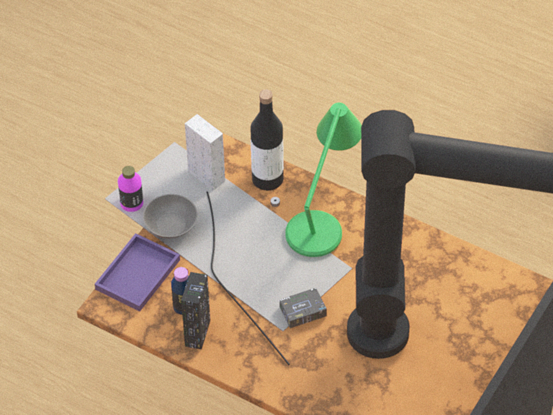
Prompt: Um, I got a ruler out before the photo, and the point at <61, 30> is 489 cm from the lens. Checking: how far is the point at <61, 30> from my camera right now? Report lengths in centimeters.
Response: 489 cm.

